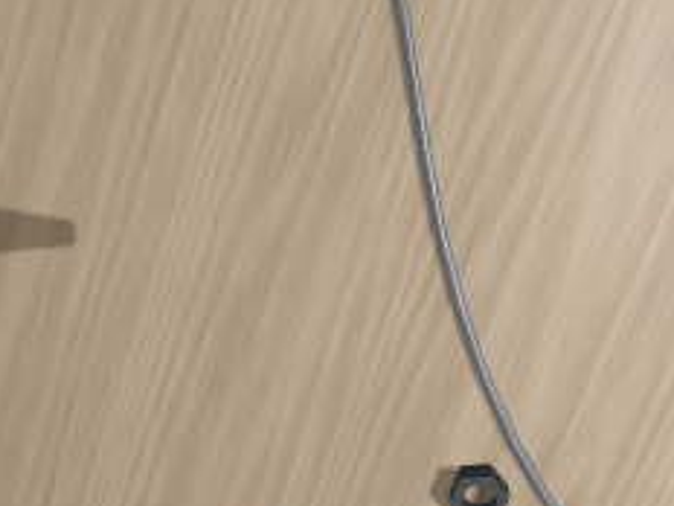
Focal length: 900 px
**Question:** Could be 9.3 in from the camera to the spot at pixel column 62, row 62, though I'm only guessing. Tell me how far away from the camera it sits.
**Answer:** 10.5 in

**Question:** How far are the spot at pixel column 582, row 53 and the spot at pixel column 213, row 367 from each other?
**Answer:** 5.7 in

